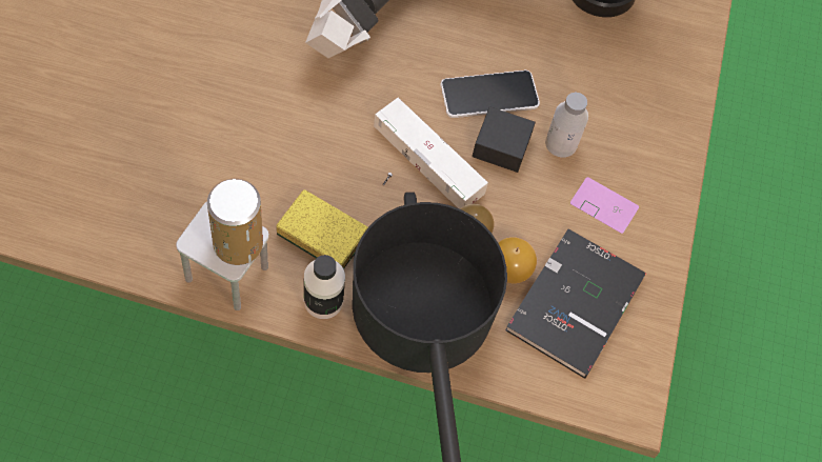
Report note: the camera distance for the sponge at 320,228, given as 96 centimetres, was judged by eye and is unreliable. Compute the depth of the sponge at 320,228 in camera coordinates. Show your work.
True size ≈ 7.7 cm
Endpoints: (307, 253), (334, 208)
Apparent size = sqrt((334 - 307)^2 + (253 - 208)^2) = 52 px
Focal length ≈ 1180 px
Distance from the camera = focal length * true size / apparent size = 1180 * 7.7 / 52 = 174.7 cm
